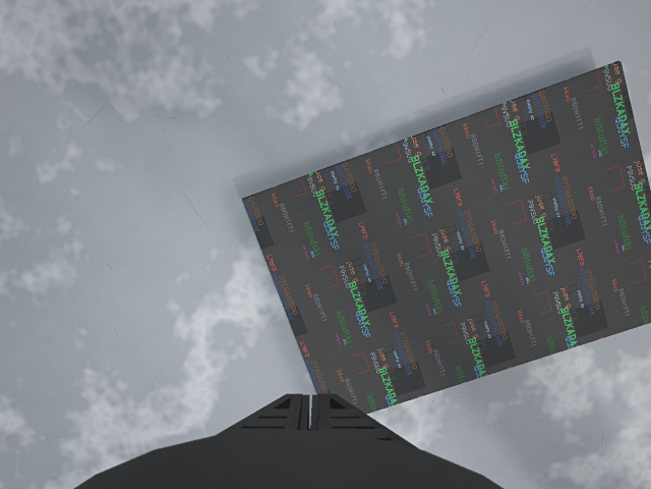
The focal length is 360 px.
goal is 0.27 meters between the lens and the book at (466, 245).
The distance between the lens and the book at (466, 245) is 0.222 meters.
